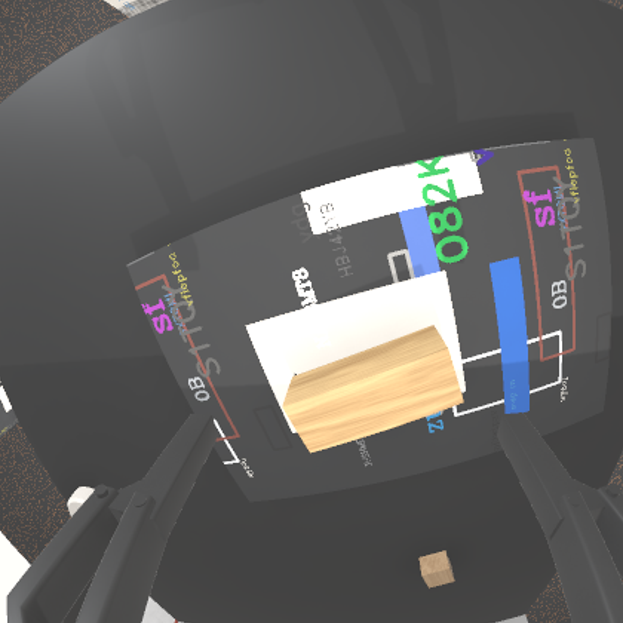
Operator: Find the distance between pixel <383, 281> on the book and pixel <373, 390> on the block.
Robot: approx. 49 millimeters
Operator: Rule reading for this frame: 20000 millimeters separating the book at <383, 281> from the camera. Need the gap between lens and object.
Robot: About 149 millimeters, going by the photo. Is 20000 millimeters a typo?
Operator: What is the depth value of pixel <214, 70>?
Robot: approx. 139 millimeters
